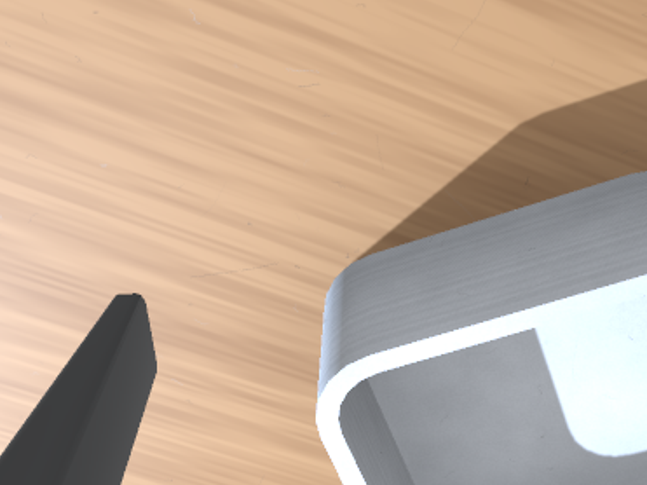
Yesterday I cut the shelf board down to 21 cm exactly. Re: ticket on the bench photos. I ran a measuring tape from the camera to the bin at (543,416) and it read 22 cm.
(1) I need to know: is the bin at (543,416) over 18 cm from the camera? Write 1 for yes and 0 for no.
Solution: 1
